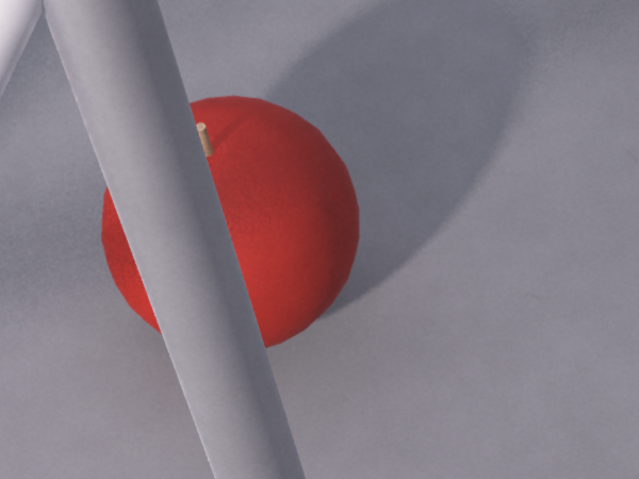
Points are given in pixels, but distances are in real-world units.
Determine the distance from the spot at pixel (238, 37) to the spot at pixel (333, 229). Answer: ~0.113 m
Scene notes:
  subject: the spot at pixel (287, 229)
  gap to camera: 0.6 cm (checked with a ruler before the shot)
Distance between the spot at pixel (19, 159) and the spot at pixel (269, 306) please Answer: ~0.118 m
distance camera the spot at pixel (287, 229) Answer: About 0.604 m, going by the photo. Is 0.6 cm a typo?
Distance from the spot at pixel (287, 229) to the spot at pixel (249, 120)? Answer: ~0.03 m
